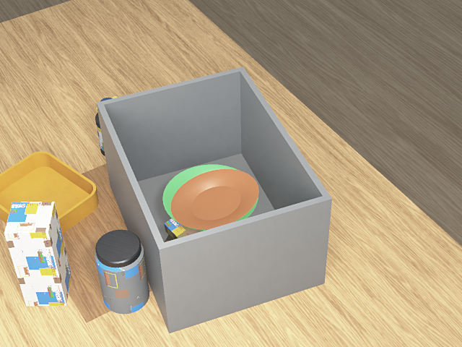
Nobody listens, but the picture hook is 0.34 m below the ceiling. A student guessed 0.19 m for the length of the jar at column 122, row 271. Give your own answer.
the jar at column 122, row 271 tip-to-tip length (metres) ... 0.15
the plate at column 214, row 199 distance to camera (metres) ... 1.56
